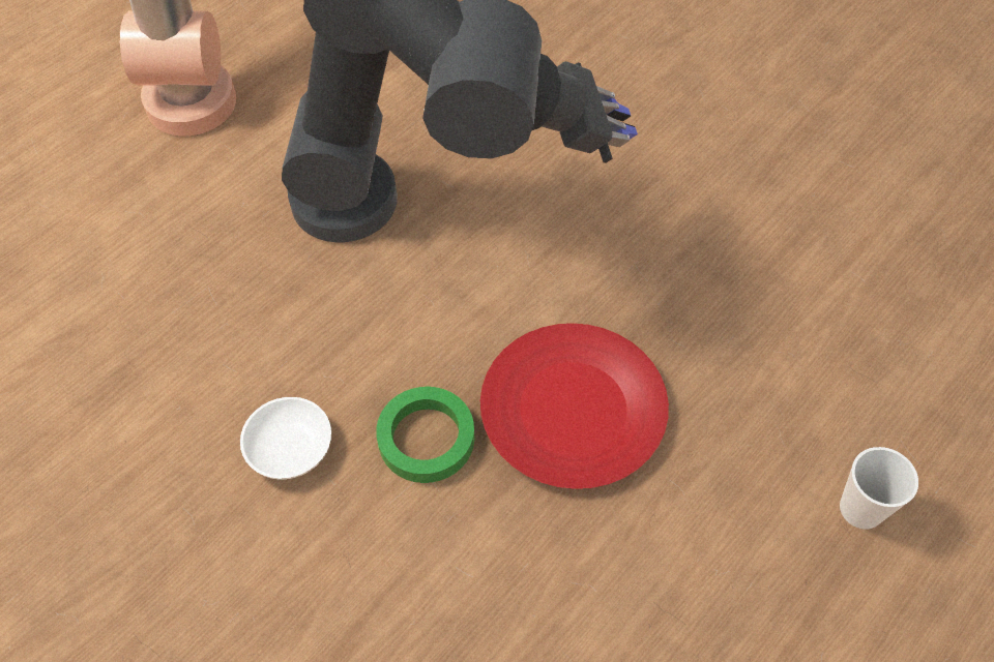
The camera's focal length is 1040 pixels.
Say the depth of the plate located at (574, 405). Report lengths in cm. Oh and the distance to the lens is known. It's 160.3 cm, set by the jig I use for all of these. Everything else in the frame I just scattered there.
It's 160.3 cm.
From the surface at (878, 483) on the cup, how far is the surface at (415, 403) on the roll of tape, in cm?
I get 68.9 cm.
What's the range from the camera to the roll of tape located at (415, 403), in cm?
158.8 cm.
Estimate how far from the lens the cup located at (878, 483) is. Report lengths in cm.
That's 149.6 cm.
